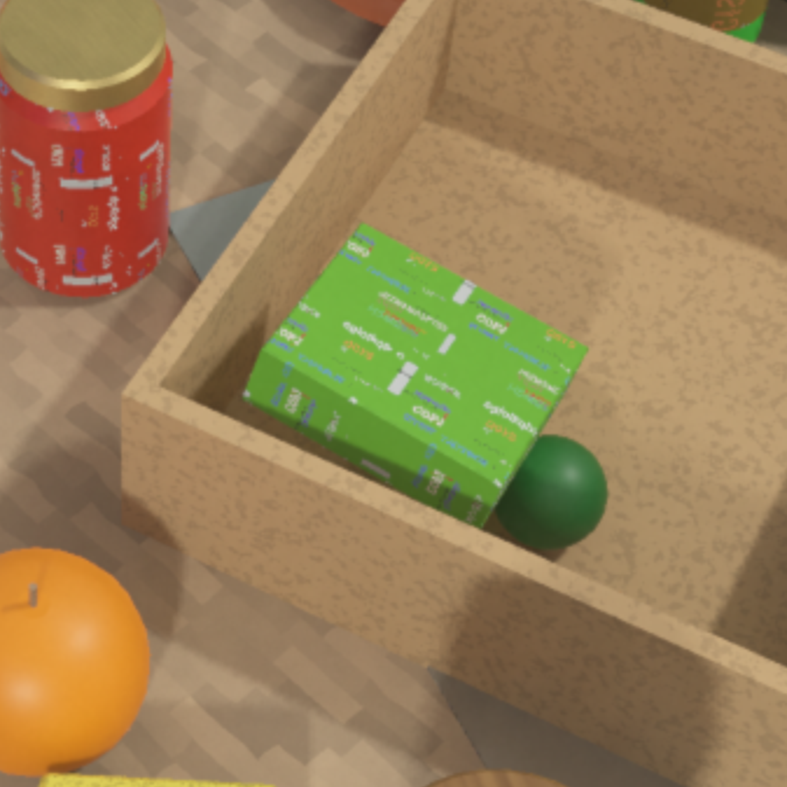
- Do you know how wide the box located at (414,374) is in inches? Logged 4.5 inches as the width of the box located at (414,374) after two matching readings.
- The answer is 4.5 inches.
